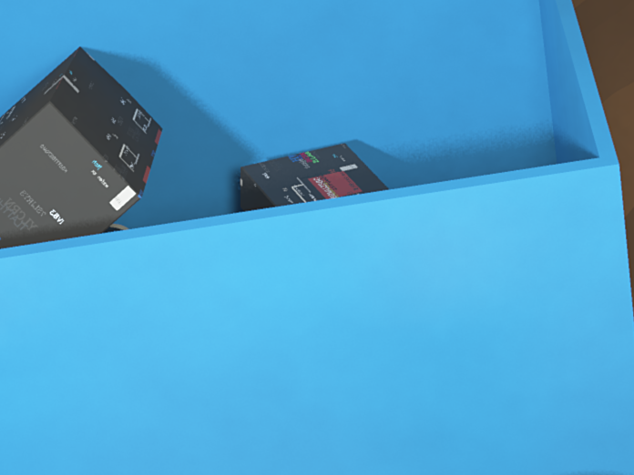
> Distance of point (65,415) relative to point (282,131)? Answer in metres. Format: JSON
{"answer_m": 0.32}
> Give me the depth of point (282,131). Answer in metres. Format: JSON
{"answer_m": 1.57}
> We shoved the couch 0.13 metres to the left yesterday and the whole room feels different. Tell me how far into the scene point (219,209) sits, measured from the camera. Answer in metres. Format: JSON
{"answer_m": 1.6}
